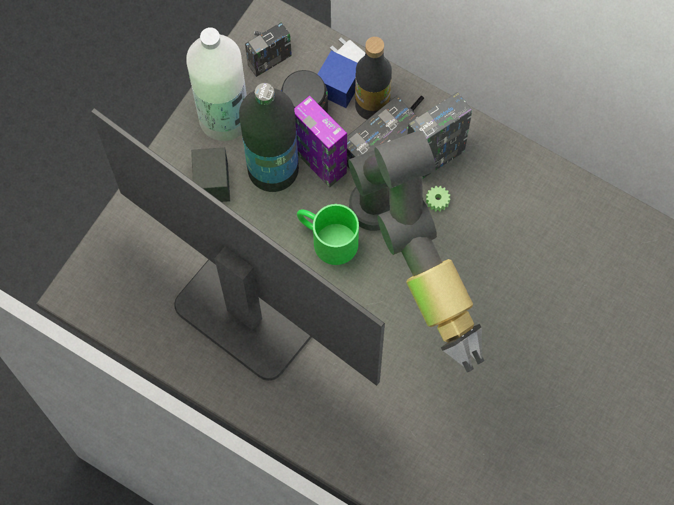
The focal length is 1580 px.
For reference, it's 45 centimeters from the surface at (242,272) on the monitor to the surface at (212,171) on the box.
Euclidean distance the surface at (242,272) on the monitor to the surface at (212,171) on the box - 45 centimeters.
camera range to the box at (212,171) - 358 centimeters.
